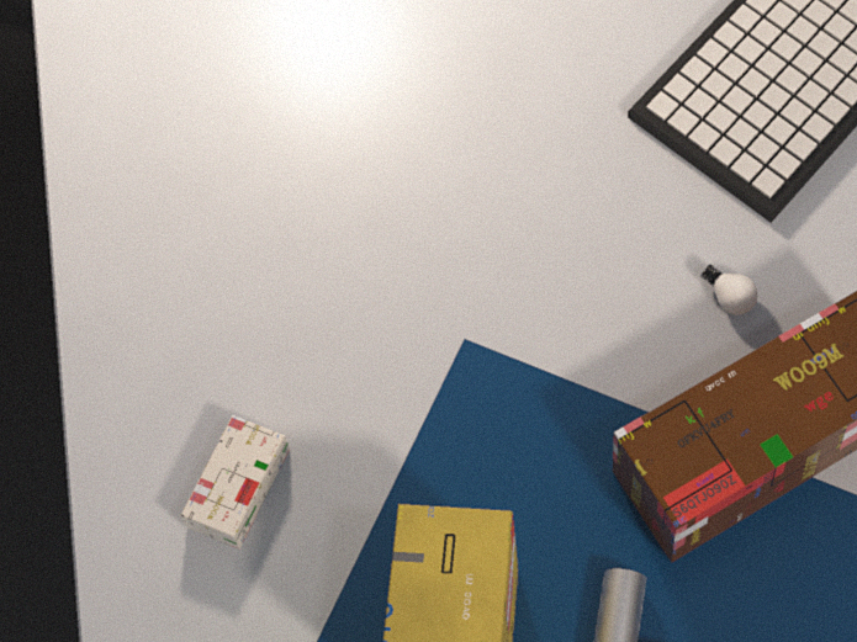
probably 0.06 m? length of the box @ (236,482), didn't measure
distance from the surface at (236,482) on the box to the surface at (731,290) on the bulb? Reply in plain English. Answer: About 0.35 m.
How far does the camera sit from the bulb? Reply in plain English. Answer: Approximately 1.41 m.
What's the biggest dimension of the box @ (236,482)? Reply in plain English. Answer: I make the box @ (236,482) about 0.08 m.
